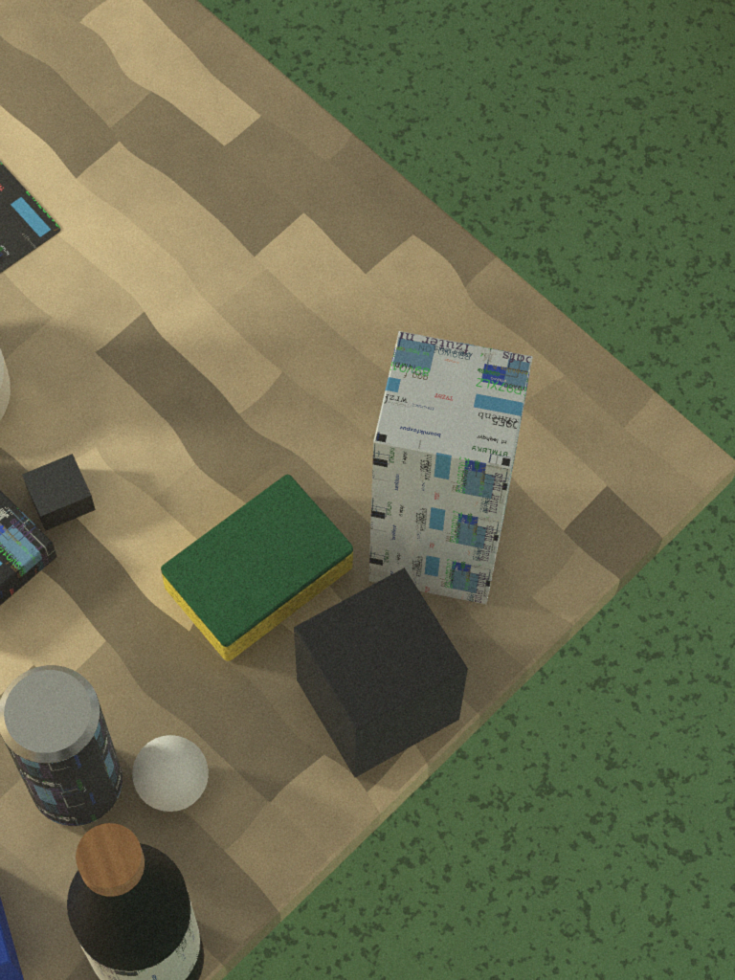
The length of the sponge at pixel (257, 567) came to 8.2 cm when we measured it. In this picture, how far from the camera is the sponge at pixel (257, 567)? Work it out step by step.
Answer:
Actual size: about 8.2 cm (given)
Edges: (189, 618), (325, 515)
Apparent size = sqrt((325 - 189)^2 + (618 - 515)^2) = 171 px
Focal length: about 2120 px
Distance from the camera = focal length * actual size / apparent size = 2120 * 8.2 / 171 = 101.7 cm
